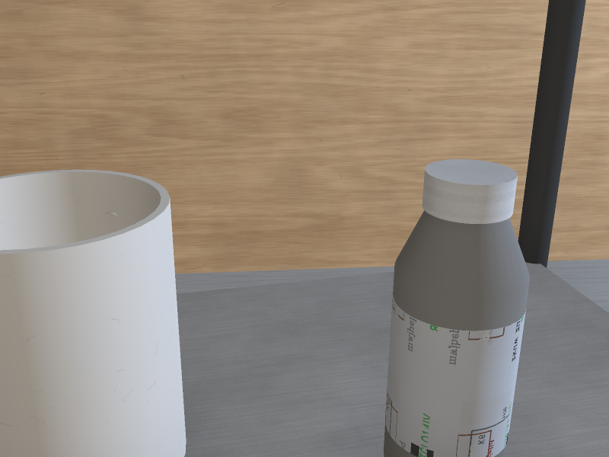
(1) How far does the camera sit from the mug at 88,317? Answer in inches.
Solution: 8.2
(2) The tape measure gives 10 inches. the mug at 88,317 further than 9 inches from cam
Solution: yep
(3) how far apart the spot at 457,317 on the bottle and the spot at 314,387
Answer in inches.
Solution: 5.3
